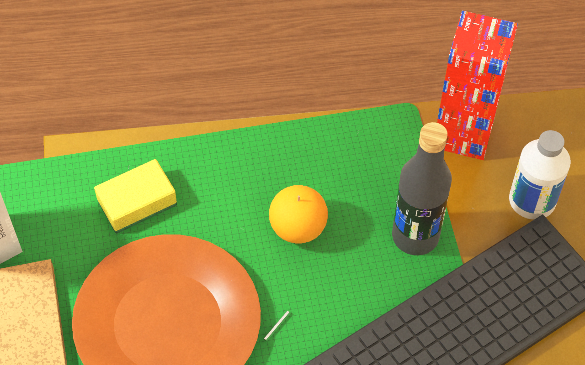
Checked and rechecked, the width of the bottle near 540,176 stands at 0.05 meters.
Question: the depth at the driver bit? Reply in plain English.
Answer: The depth is 1.31 meters.

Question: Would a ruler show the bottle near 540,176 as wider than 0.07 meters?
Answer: no

